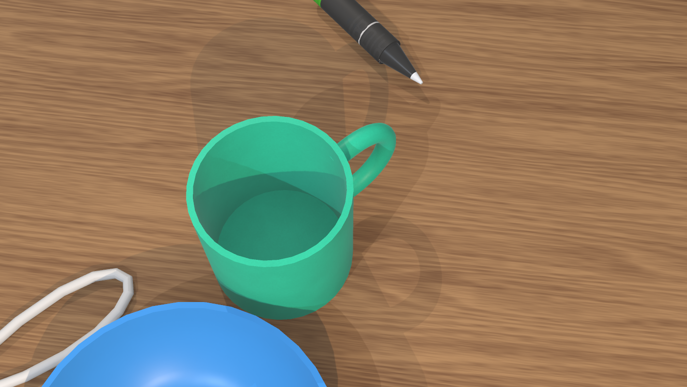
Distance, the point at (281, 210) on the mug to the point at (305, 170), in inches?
about 1.3 in
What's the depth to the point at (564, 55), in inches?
about 19.3 in
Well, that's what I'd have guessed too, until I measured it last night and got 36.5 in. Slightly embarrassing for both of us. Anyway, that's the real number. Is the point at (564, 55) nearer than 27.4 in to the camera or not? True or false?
false
